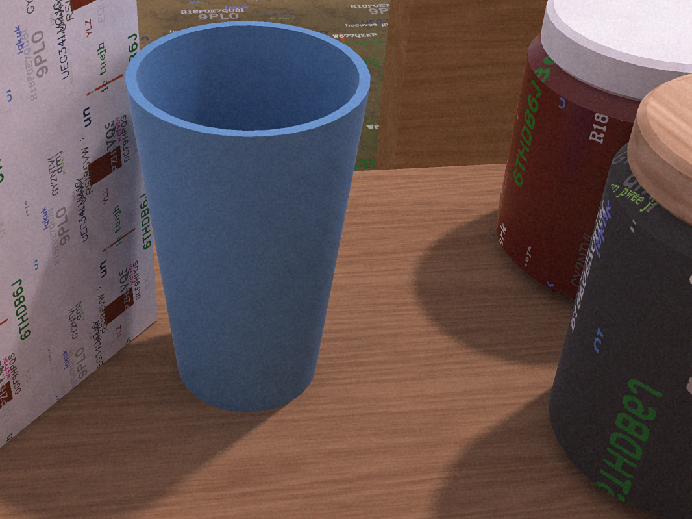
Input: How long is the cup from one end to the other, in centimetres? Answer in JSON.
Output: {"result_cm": 12}
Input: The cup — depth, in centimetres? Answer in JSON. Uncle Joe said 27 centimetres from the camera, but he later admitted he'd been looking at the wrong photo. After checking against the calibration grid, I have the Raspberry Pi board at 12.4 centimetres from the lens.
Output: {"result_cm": 26.8}
